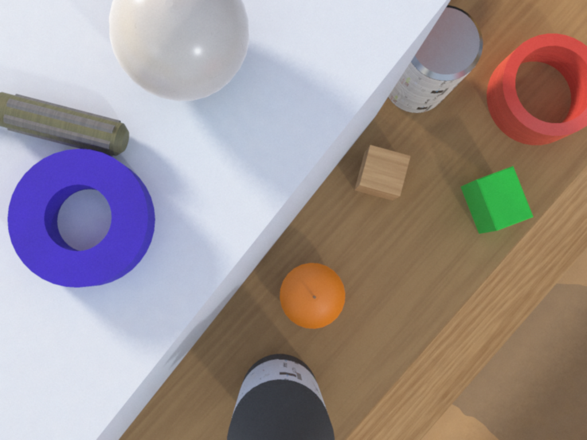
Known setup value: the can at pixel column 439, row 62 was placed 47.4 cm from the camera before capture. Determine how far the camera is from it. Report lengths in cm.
47.4 cm
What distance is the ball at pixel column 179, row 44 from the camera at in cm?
24 cm
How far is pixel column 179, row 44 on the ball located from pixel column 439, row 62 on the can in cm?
28.1 cm
